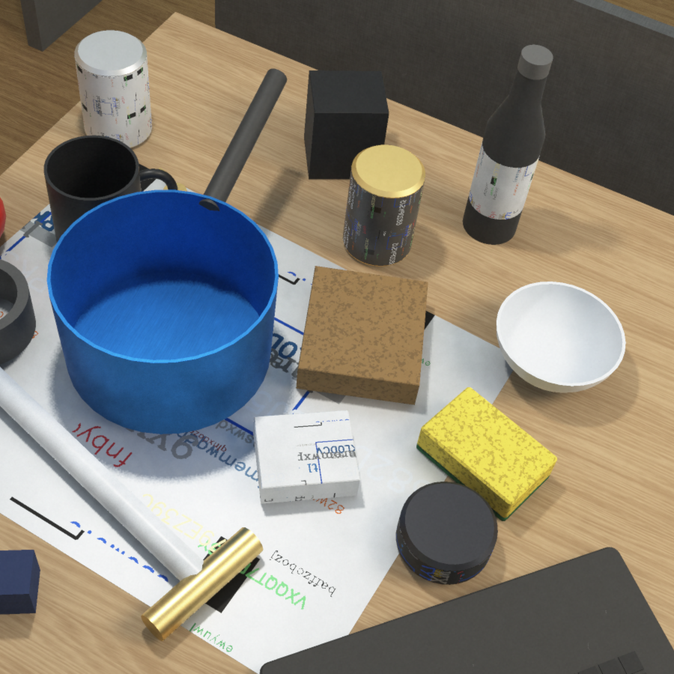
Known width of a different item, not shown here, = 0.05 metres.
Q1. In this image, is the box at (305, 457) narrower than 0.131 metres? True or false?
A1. true

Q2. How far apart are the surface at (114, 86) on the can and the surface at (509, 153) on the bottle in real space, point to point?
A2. The distance is about 0.415 metres.

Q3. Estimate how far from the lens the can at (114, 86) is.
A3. Looks like 1.119 metres.

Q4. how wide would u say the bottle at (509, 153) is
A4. I'd say 0.058 metres.

